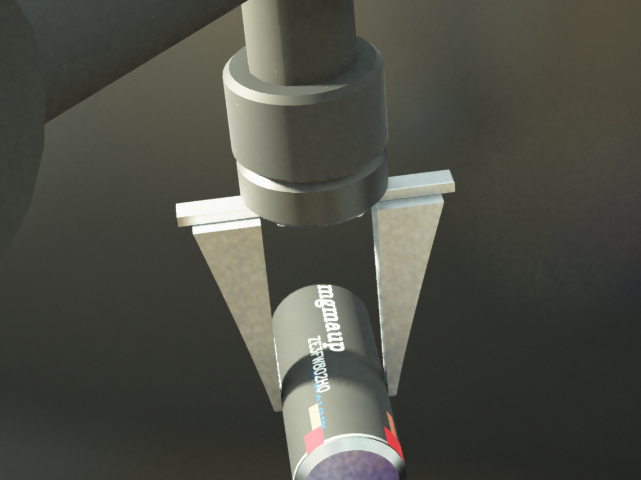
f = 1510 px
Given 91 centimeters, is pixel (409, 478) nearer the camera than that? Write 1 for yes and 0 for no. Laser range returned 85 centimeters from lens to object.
1
